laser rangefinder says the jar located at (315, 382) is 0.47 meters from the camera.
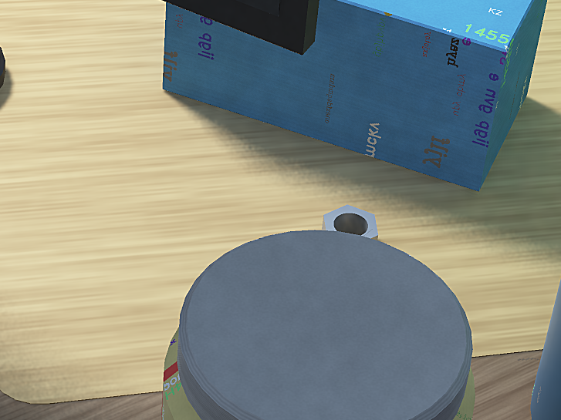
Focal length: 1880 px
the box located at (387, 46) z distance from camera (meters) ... 0.7
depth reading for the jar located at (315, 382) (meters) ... 0.47
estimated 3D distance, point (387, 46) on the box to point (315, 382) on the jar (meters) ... 0.25
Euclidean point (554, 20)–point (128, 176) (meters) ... 0.21
